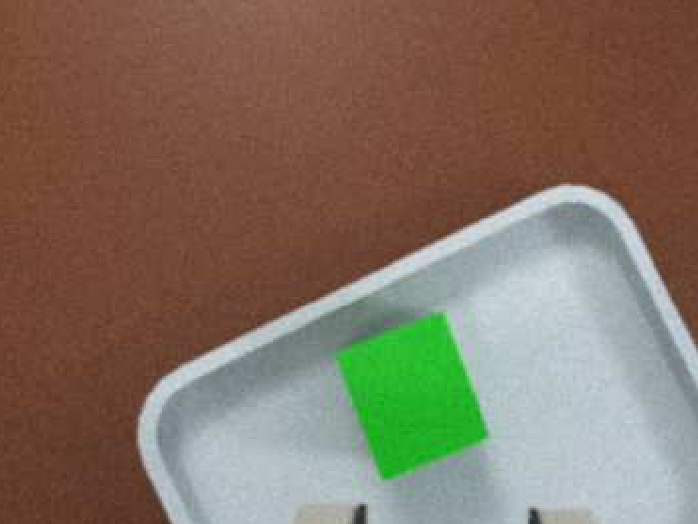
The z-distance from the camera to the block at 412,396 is 217 mm.
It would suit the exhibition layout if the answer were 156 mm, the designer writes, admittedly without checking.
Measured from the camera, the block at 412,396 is 217 mm away.
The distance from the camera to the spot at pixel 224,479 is 252 mm.
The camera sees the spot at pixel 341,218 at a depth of 260 mm.
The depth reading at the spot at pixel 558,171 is 259 mm.
